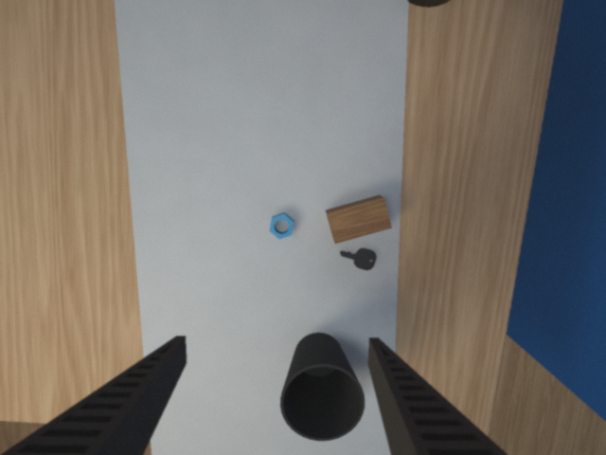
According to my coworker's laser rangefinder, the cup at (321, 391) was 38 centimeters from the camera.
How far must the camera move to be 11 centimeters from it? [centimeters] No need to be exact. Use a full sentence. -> That comes to 27 centimeters.
